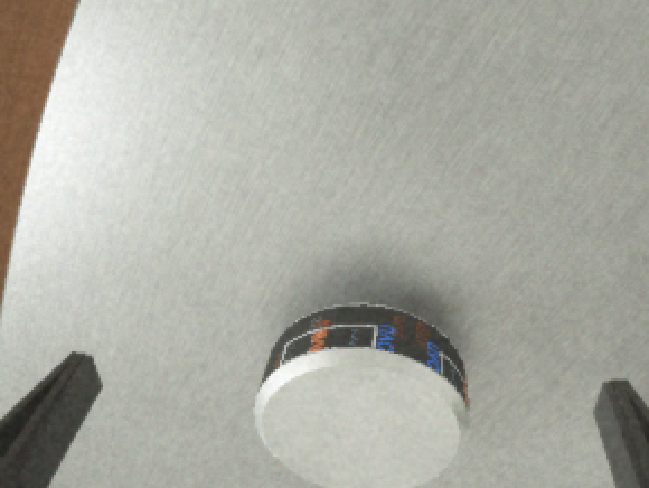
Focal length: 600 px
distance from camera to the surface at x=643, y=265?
8.1 inches or so.

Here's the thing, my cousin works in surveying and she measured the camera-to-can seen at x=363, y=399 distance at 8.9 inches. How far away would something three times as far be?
It works out to 26.7 inches.

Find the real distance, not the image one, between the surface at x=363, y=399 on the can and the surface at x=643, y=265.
I get 5 inches.

